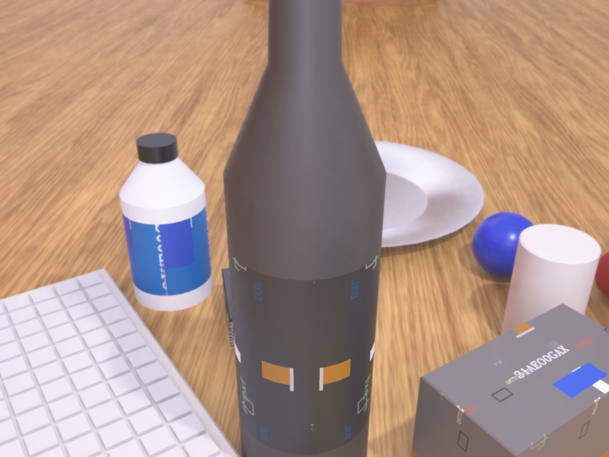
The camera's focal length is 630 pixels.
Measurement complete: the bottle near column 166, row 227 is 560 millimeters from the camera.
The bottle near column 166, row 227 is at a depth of 560 millimeters.
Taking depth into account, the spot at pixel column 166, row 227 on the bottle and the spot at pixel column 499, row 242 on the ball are 317 millimeters apart.
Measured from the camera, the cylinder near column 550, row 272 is 497 millimeters away.
